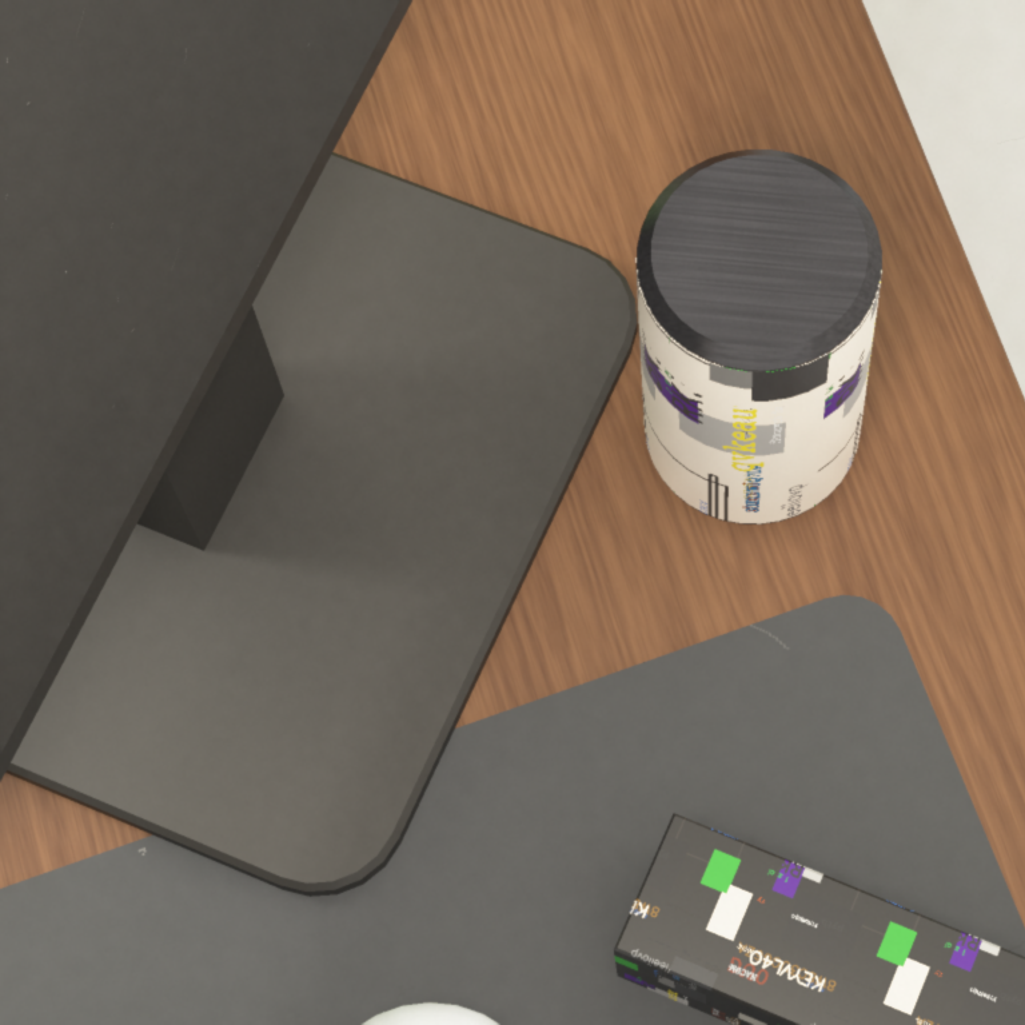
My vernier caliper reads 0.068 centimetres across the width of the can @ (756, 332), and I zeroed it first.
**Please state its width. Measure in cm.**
That 0.068 centimetres doesn't fit this picture. I'd estimate 6.3 centimetres.

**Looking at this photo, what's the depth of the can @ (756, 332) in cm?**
72.3 centimetres

